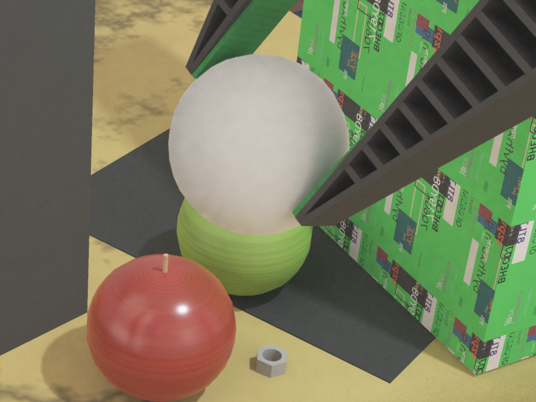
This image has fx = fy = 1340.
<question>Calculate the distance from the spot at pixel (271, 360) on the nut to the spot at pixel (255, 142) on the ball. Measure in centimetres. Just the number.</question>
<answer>37.5</answer>
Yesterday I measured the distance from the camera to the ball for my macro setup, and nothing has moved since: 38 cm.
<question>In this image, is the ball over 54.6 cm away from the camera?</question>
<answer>no</answer>
